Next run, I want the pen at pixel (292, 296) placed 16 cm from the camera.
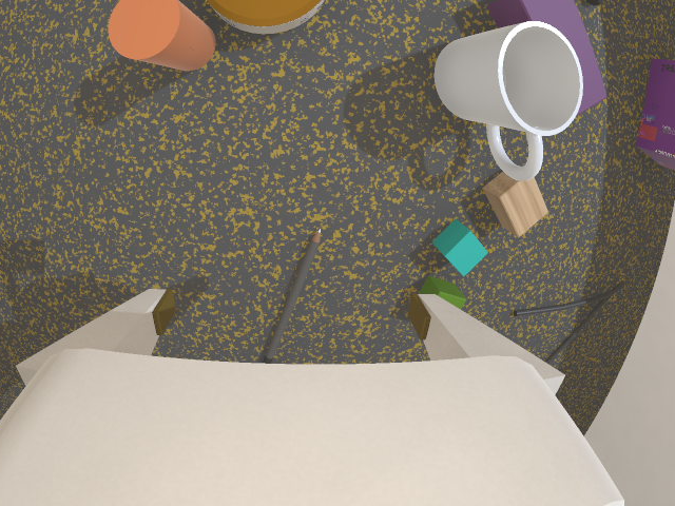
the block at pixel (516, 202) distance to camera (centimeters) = 25
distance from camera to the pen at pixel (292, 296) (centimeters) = 29
